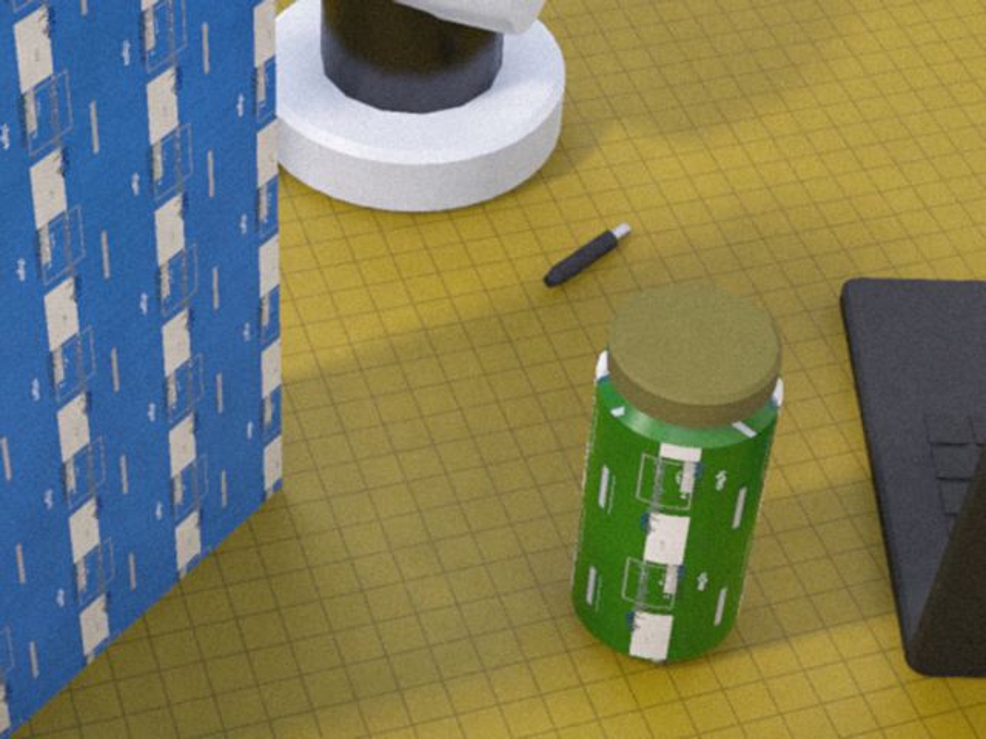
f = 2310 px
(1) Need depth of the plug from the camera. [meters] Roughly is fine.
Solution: 1 m
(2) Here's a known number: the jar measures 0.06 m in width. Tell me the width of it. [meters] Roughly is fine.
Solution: 0.06 m
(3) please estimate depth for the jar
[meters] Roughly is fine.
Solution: 0.75 m
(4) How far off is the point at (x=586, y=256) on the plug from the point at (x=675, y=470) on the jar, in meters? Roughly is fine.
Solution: 0.23 m
